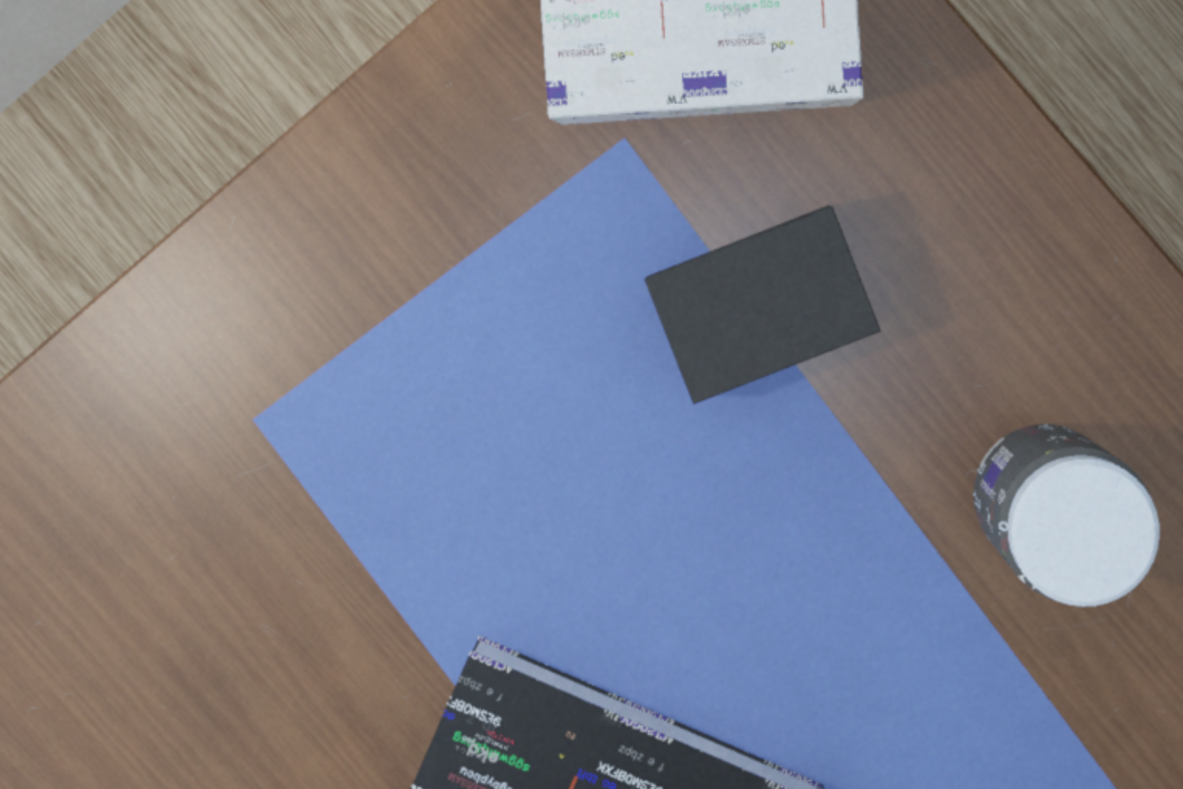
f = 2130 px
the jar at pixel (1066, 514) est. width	5.8 cm
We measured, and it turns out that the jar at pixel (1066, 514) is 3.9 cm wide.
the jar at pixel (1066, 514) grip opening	3.9 cm
